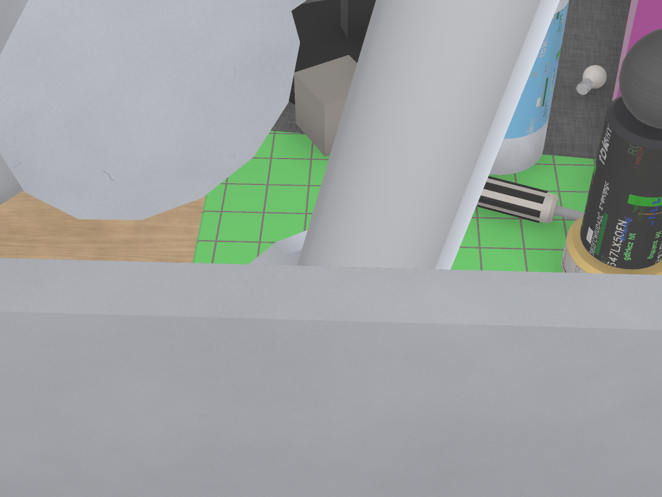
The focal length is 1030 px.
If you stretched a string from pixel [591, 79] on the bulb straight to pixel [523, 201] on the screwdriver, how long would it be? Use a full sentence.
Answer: Taking depth into account, pixel [591, 79] on the bulb and pixel [523, 201] on the screwdriver are 19.7 cm apart.
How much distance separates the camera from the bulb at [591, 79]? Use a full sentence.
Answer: Along the camera's viewing axis, the bulb at [591, 79] is 97.5 cm out.
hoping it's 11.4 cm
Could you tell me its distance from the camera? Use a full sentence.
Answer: The camera sees the bulb at [591, 79] at a depth of 97.5 cm.
